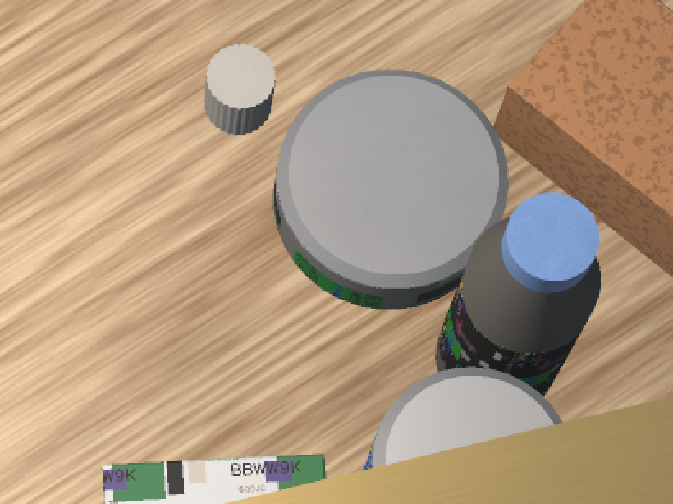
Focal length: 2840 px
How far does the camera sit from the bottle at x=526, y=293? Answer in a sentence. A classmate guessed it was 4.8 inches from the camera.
The distance between the lens and the bottle at x=526, y=293 is 36.9 inches.

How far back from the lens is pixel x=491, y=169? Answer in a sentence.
In camera coordinates, pixel x=491, y=169 has a depth of 41.1 inches.

